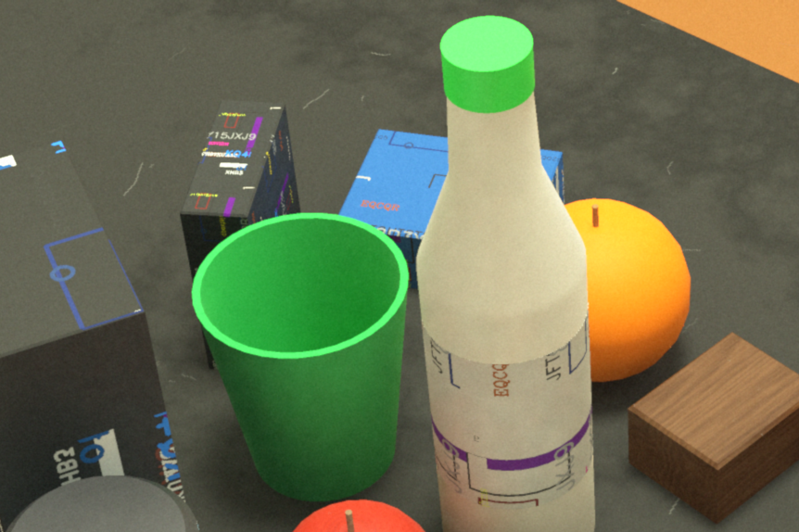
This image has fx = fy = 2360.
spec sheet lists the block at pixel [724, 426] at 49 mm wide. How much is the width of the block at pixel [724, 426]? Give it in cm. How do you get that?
Physical size: about 4.9 cm (as stated)
No estimate is needed, so the answer is 4.9 cm.
